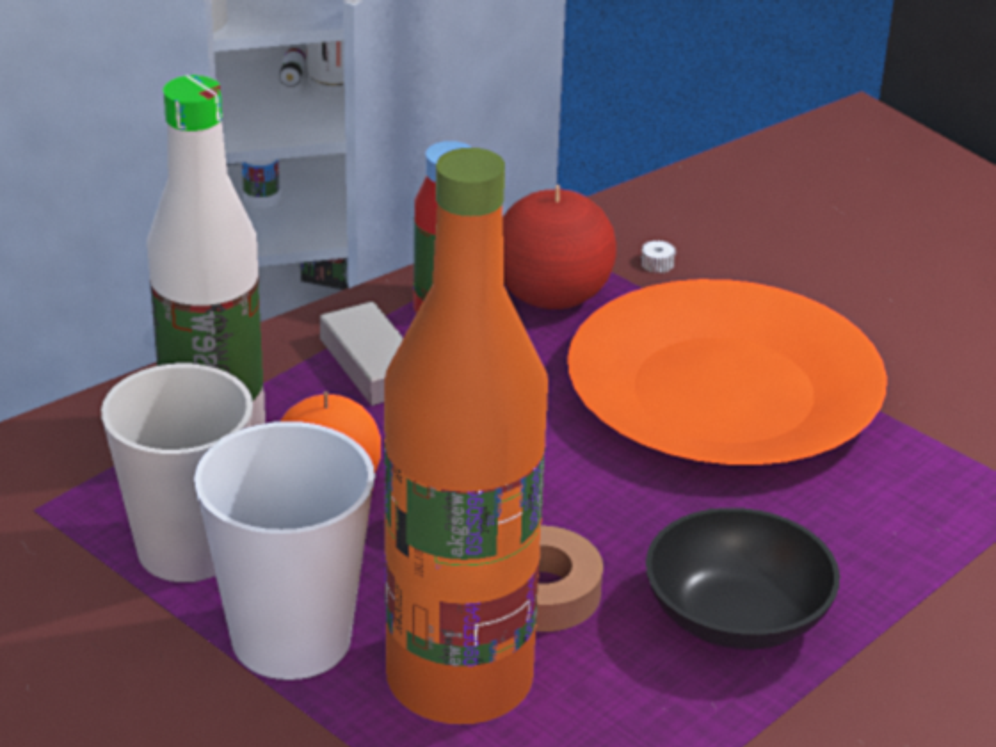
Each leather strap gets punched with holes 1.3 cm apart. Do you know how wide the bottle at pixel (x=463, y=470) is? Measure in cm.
7
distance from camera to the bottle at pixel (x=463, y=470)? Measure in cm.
100
